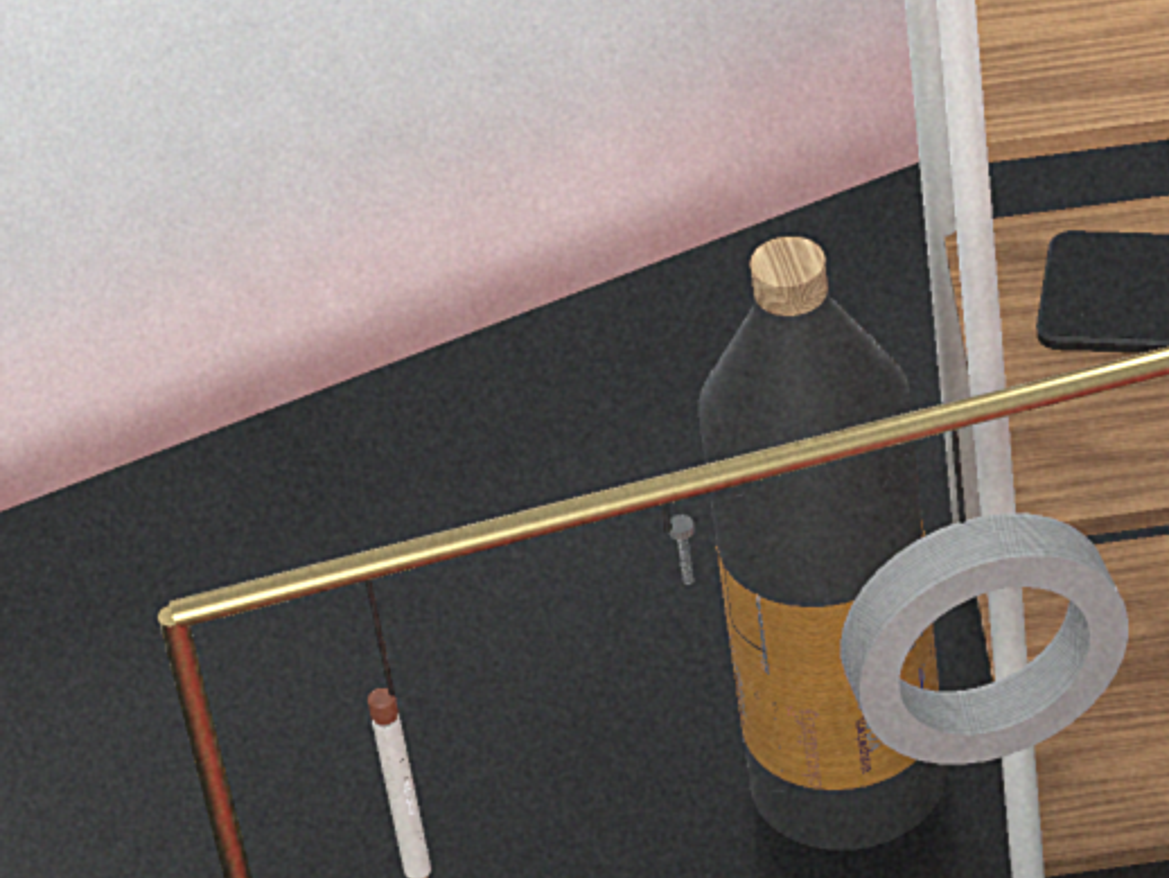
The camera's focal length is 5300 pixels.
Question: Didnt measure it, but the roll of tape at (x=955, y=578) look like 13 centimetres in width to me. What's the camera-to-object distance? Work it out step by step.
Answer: Actual span ≈ 10.5 cm
Opposite edges: (858, 700), (1109, 575)
Span in pixels = √((1109 - 858)² + (700 - 575)²) = 280 px
Depth = focal length · actual span / span in pixels = 5300 · 10.5 / 280 = 198.8 cm
